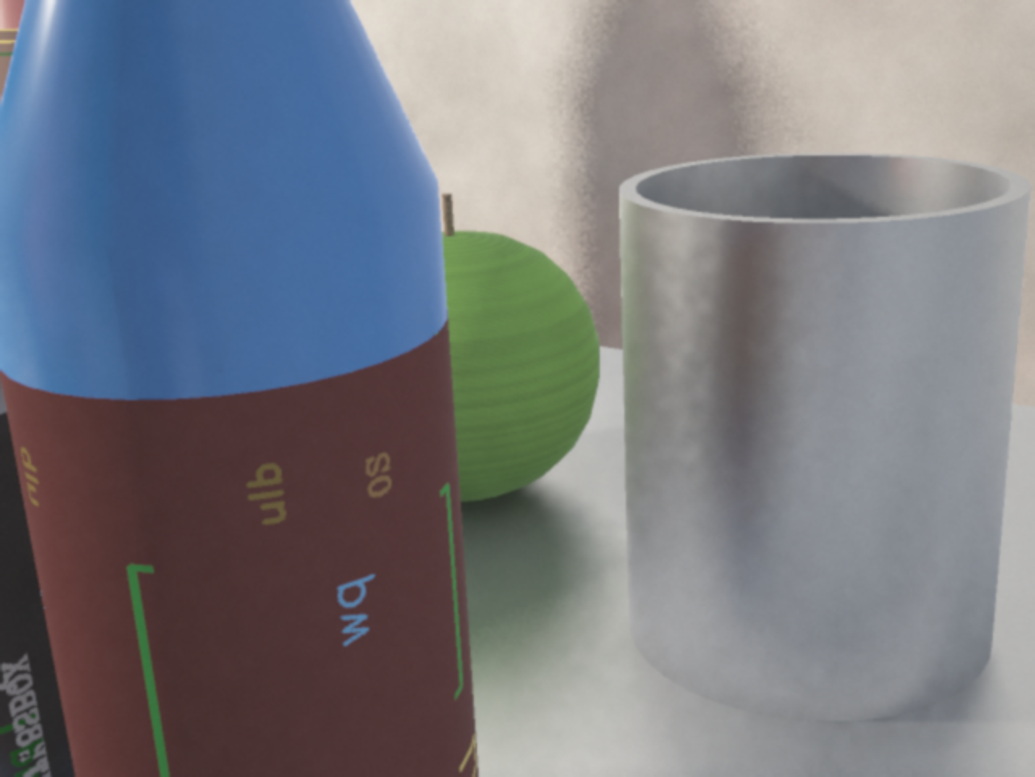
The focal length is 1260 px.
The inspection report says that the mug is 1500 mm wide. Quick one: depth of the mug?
205 mm from the camera.

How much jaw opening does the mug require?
It looks closer to 67 mm, so I'd double-check that 1500 mm.

